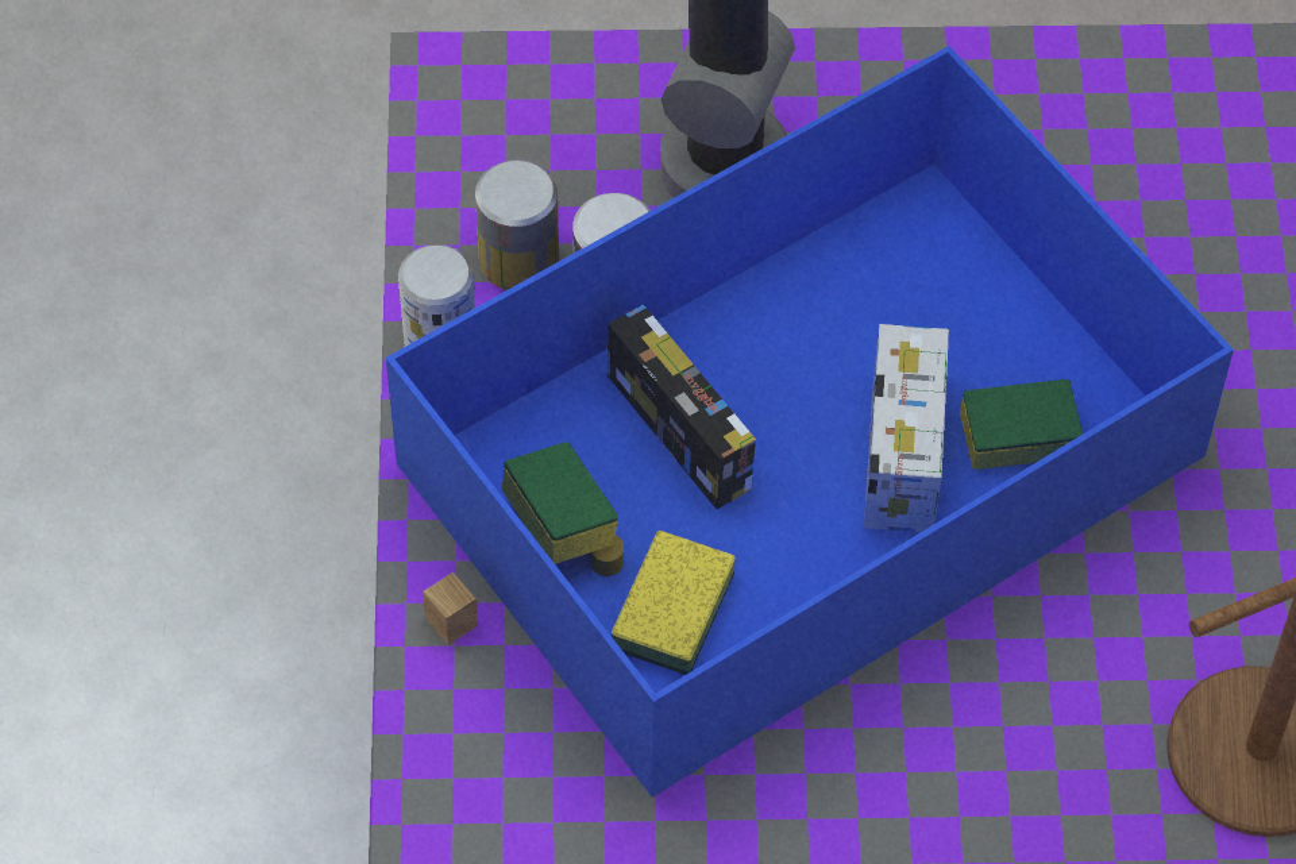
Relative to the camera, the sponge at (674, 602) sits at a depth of 2.99 meters.
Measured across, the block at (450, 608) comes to 0.04 meters.
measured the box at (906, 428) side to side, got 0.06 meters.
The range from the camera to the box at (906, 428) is 2.92 meters.
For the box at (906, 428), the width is 0.06 meters.
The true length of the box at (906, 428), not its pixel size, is 0.17 meters.
